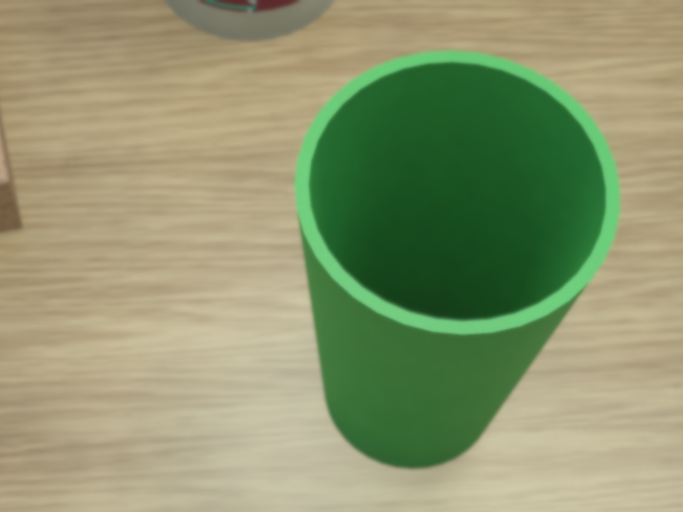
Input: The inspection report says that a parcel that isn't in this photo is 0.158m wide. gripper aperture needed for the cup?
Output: 0.067m
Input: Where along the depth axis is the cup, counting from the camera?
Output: 0.396m
